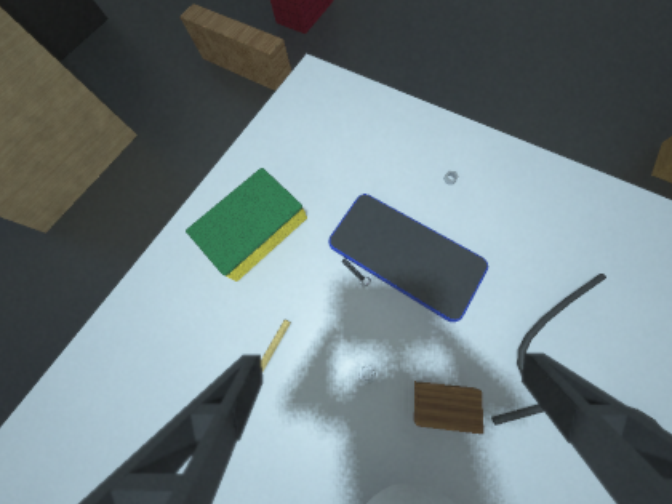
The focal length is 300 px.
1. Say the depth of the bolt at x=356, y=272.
0.291 metres
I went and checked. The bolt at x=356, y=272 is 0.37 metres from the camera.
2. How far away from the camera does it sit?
0.37 metres
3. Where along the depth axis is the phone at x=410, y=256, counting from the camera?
0.369 metres
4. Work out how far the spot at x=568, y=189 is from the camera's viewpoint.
0.388 metres
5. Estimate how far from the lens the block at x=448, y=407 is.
0.309 metres
